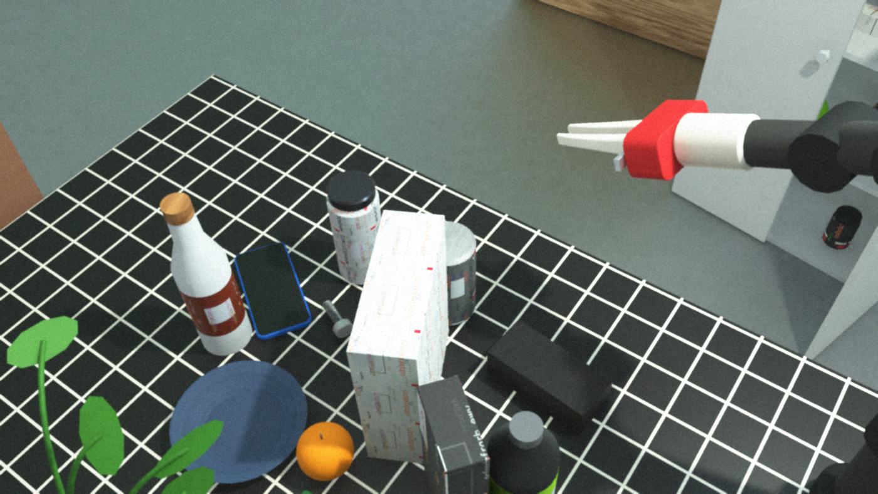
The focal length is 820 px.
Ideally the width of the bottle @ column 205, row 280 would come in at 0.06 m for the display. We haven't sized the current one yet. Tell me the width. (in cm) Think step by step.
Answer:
Depth ≈ 87.8 cm
Edges: (176, 282), (229, 264)
Apparent size = √((229 − 176)² + (282 − 264)²) = 56 px
True size = depth × apparent size / focal length = 87.8 × 56 / 820 = 6.0 cm
